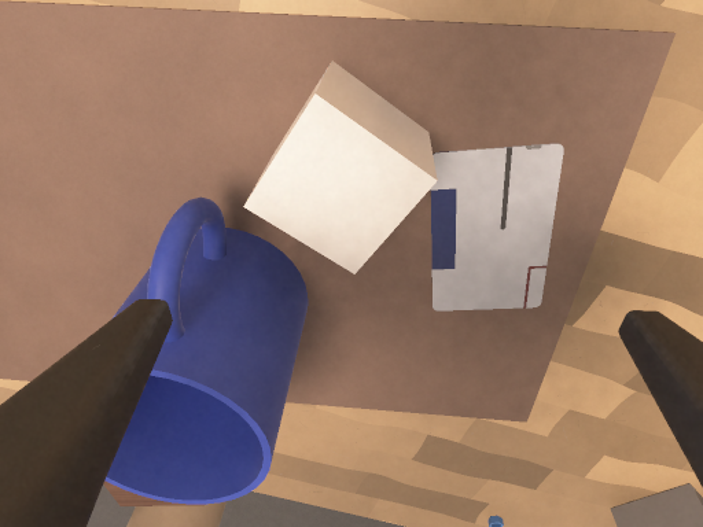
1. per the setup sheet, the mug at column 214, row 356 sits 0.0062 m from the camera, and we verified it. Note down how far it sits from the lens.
Roughly 0.166 m. The 0.0062 m figure must have the wrong number or unit.
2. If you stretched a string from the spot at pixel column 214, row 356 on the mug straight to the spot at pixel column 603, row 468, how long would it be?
0.282 m.
